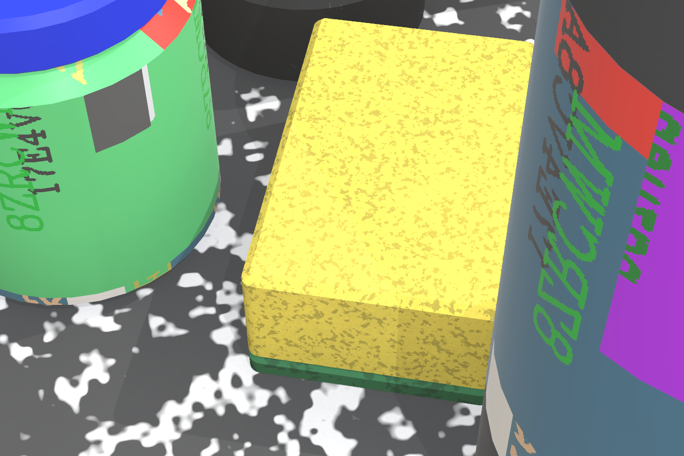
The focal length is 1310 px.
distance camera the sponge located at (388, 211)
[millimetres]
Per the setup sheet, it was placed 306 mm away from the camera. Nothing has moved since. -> 306 mm
